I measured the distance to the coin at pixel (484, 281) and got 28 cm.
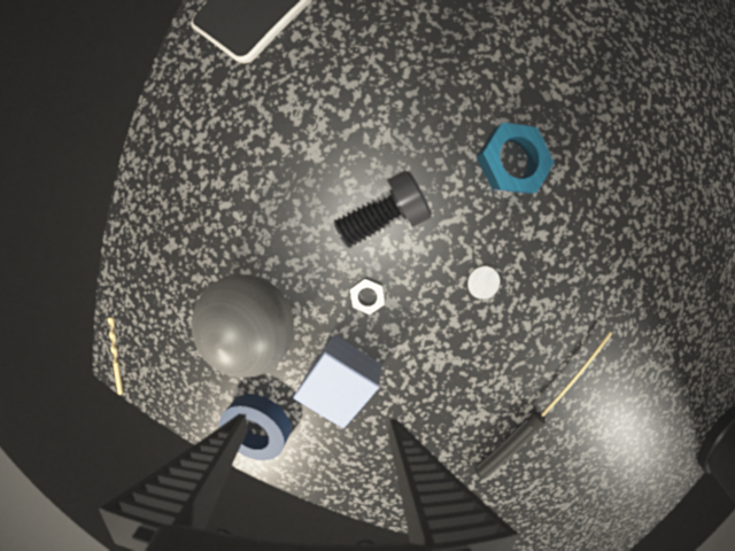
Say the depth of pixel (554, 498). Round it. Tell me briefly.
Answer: 33 cm.
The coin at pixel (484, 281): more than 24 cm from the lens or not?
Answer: Yes.
